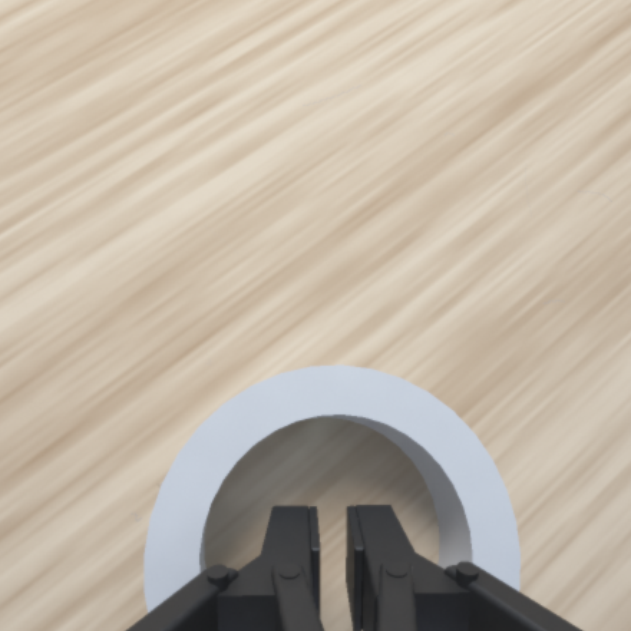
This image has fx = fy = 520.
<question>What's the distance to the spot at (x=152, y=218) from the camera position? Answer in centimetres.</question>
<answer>17.9</answer>
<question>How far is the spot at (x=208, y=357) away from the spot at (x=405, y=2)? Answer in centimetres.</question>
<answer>16.3</answer>
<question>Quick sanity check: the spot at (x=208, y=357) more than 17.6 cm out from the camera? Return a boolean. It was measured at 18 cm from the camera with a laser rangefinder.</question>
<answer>True.</answer>
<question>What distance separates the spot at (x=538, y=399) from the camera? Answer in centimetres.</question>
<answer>19.6</answer>
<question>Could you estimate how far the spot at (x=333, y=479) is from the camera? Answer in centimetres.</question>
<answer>17.7</answer>
